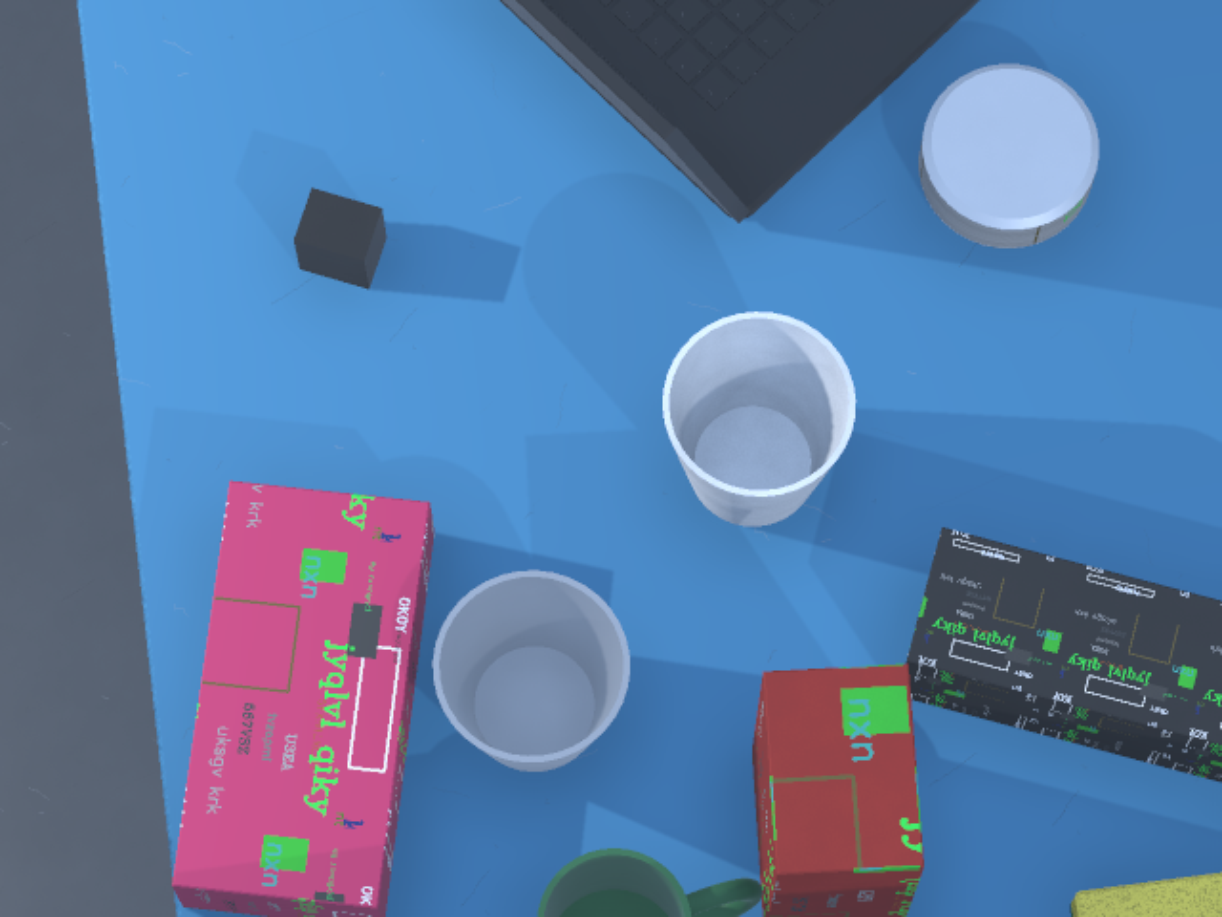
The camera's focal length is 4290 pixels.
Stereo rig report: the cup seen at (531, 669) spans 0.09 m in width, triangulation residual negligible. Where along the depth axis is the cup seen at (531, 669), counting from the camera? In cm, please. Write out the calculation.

Actual span = 9.0 cm, as given
Endpoints: (463, 735), (599, 598)
Apparent span = √((599 - 463)² + (735 - 598)²) = 193 px
Depth = focal length × actual span / apparent span = 4290 × 9.0 / 193 = 200.1 cm
